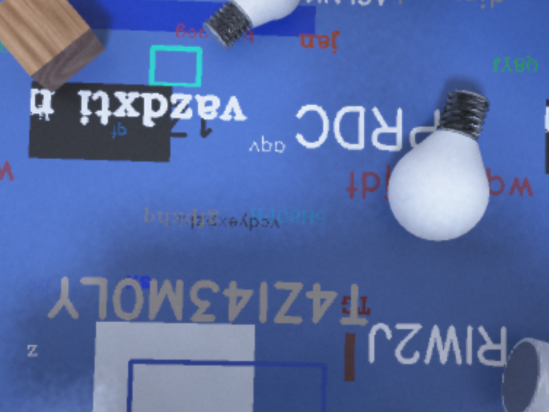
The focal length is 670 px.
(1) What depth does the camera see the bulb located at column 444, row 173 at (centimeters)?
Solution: 19.6 cm
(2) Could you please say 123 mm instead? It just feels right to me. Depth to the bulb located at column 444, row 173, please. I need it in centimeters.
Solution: 19.6 cm
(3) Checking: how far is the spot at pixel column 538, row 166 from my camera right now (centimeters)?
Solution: 22.8 cm
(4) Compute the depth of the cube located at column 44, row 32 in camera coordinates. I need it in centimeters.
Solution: 19.9 cm
